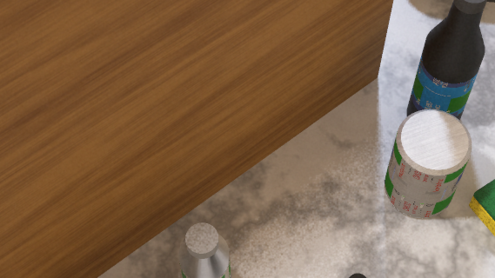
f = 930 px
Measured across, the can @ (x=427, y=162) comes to 7 centimeters.
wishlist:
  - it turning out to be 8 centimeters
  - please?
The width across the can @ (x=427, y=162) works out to 7 centimeters.
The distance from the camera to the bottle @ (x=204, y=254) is 83 centimeters.
